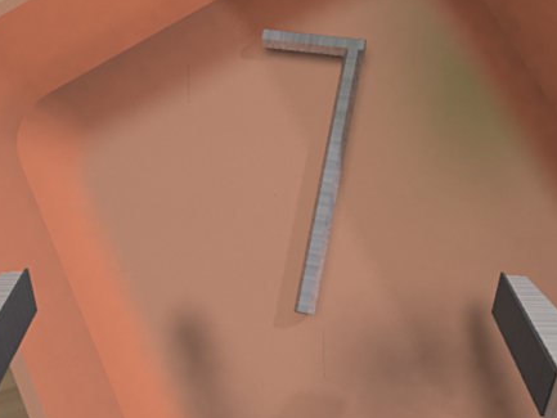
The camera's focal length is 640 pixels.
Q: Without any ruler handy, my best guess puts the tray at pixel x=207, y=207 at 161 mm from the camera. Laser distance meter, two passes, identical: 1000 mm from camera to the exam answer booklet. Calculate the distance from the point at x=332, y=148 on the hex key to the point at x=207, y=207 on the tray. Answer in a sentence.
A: The 3D distance between the point at x=332, y=148 on the hex key and the point at x=207, y=207 on the tray comes to 38 mm.
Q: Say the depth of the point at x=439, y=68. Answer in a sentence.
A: Relative to the camera, the point at x=439, y=68 sits at a depth of 173 mm.
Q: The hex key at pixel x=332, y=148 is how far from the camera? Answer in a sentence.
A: The range from the camera to the hex key at pixel x=332, y=148 is 168 mm.
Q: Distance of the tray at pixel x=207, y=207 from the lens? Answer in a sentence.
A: The camera is separated from the tray at pixel x=207, y=207 by 176 mm.
